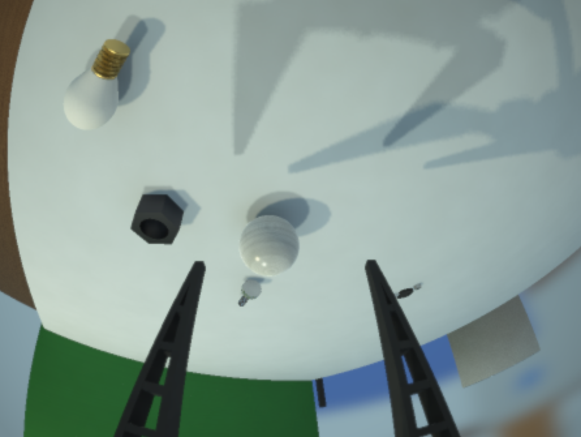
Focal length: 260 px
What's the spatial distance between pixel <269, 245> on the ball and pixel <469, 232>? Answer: 222 mm
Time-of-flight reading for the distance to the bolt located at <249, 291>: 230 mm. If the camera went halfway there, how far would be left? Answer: 115 mm
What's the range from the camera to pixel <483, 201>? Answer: 193 mm
